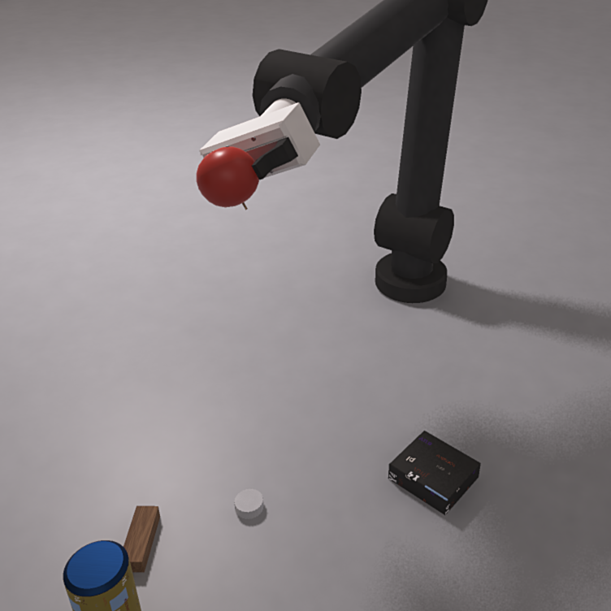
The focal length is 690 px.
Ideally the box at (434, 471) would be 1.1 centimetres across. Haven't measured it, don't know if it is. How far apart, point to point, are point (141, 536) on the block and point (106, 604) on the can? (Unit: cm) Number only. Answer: 17
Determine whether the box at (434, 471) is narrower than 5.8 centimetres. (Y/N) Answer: N
